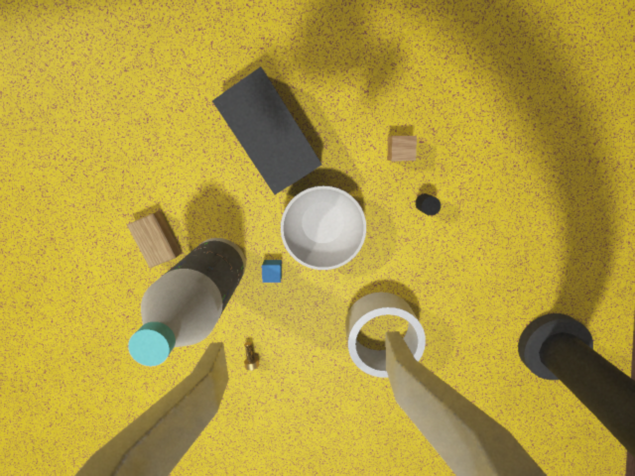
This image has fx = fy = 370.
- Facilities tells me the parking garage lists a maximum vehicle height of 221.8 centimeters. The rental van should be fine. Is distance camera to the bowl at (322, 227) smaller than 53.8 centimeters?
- Yes
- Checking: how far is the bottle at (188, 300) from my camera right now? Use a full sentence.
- The z-distance from the camera to the bottle at (188, 300) is 31.1 centimeters.
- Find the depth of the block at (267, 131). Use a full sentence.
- Measured from the camera, the block at (267, 131) is 38.5 centimeters away.
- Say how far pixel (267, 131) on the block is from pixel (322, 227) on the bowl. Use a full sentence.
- Between pixel (267, 131) on the block and pixel (322, 227) on the bowl, the distance is 13.6 centimeters.
